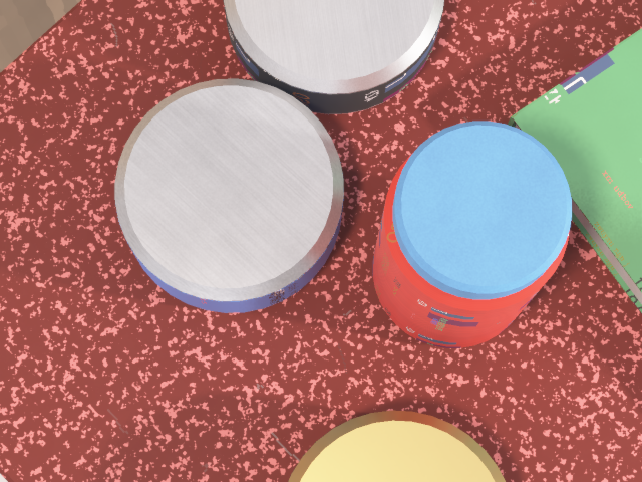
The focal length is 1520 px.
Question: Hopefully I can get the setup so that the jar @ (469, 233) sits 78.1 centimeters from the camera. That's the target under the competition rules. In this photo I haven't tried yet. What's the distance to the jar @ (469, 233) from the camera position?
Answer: around 47.7 centimeters

